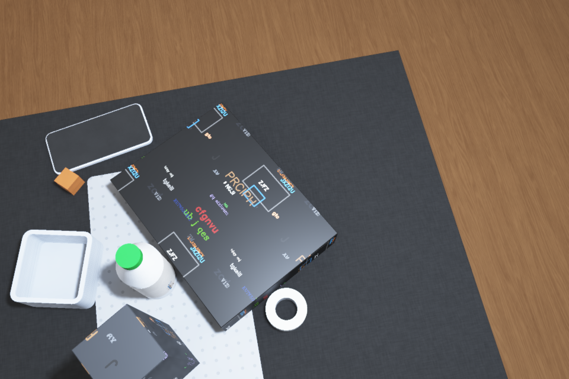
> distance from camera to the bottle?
roughly 25.4 in
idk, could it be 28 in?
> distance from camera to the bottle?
roughly 25.4 in
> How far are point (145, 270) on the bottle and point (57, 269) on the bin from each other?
roughly 8.2 in
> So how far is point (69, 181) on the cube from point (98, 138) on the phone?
roughly 3.5 in
